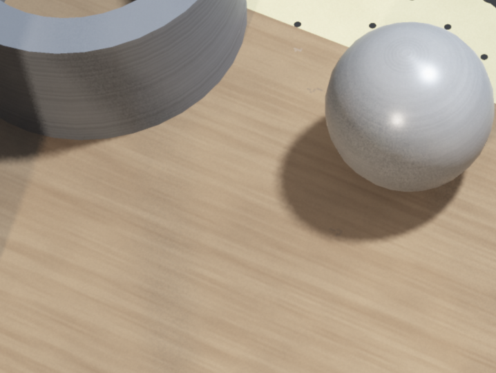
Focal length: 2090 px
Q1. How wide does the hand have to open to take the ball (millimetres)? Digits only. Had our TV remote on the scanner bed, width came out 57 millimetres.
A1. 56

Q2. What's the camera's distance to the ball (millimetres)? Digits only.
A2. 672

